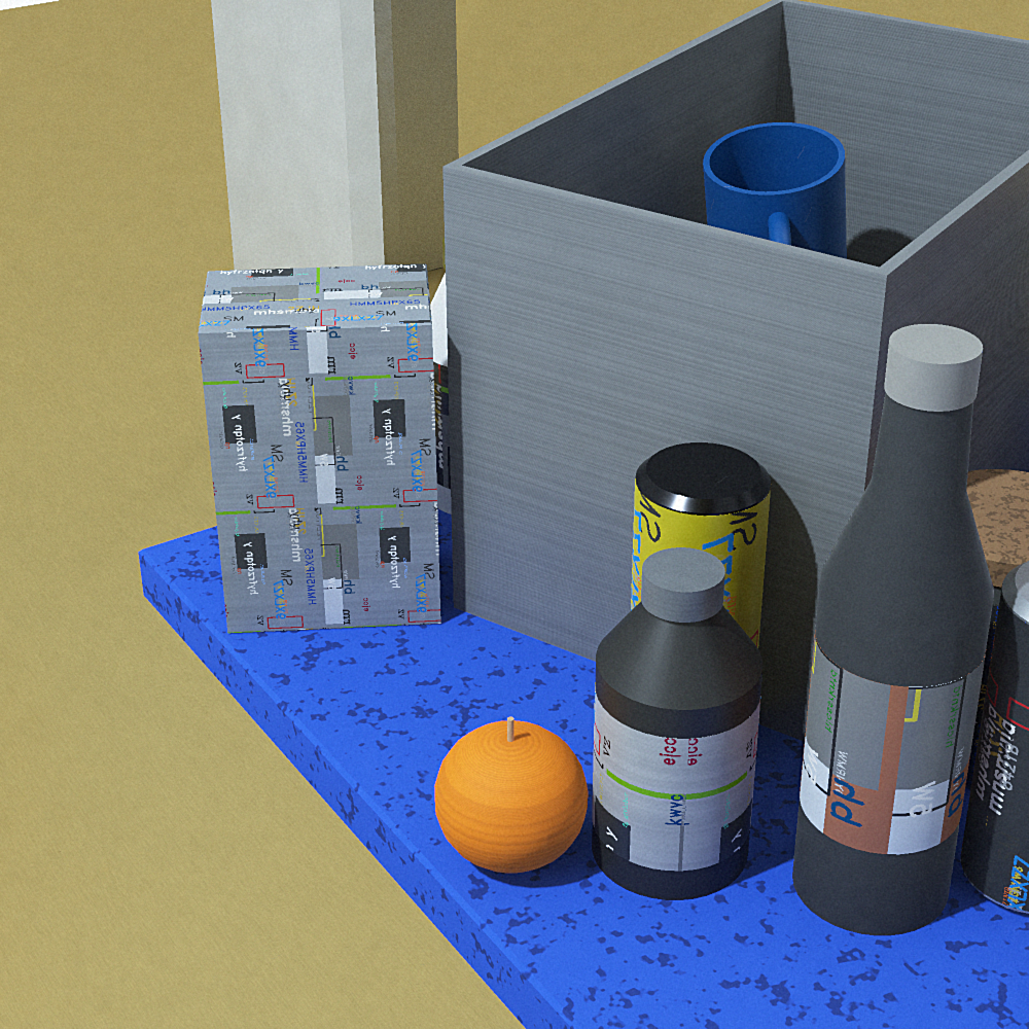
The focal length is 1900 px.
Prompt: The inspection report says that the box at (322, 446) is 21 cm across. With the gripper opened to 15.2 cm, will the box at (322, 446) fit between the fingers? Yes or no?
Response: no

